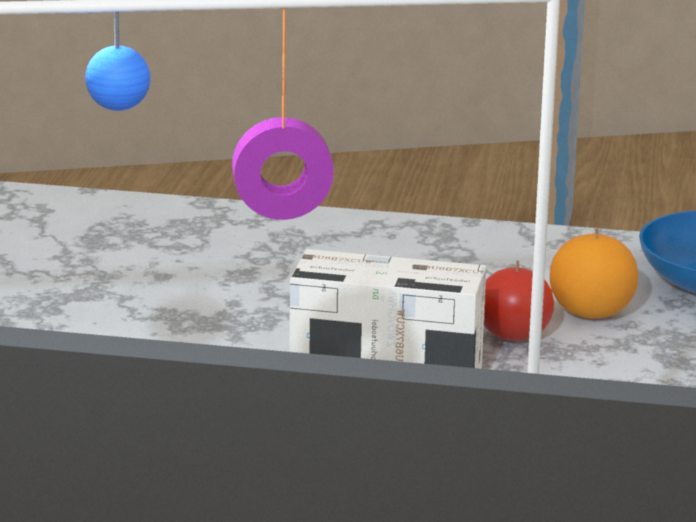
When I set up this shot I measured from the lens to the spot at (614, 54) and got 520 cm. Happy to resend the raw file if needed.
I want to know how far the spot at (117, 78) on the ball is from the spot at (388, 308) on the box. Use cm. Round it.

51 cm

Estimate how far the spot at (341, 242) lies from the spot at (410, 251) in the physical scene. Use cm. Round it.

7 cm

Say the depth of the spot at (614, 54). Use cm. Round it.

520 cm

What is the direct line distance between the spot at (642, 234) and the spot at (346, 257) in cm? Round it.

36 cm

